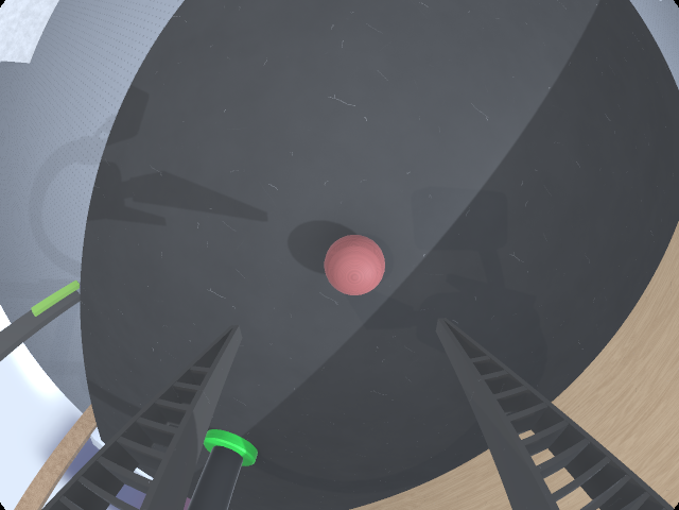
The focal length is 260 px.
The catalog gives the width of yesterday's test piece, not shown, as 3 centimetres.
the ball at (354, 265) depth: 16 centimetres
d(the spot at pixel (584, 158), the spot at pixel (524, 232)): 11 centimetres
